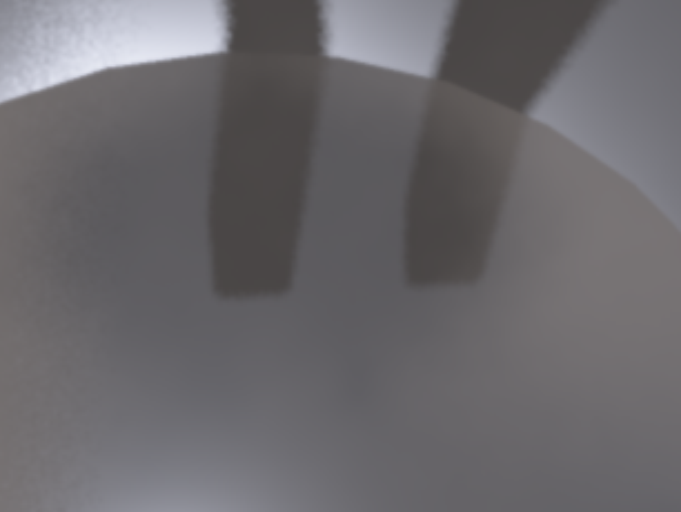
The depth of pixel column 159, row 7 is 11cm.
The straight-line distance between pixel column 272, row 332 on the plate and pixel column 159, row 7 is 4cm.
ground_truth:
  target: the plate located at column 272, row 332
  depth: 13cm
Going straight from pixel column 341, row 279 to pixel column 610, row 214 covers 3cm.
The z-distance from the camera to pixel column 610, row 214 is 13cm.
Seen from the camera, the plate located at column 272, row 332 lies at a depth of 13cm.
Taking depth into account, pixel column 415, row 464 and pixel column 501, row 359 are 2cm apart.
